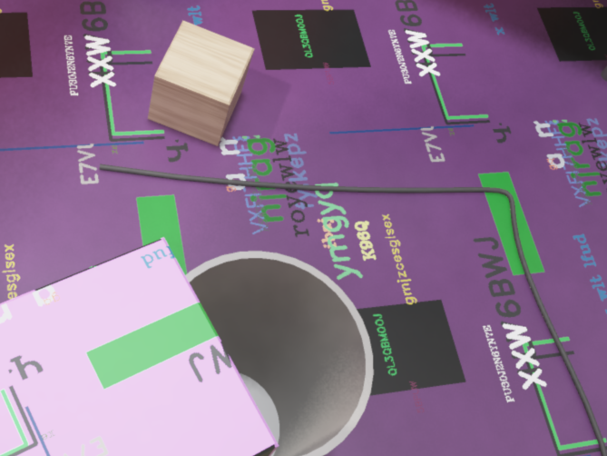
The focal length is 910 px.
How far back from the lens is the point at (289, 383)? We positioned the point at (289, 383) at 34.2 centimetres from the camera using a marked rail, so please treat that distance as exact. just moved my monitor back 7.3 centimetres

34.2 centimetres

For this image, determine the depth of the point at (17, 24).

41.5 centimetres

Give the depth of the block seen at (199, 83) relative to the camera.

38.2 centimetres

